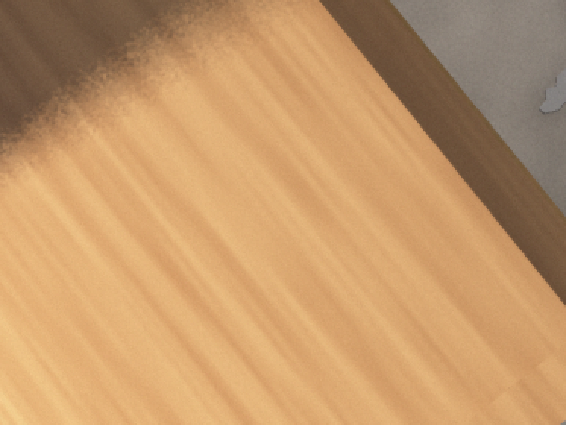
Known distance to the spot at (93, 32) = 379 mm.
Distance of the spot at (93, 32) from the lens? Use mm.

379 mm

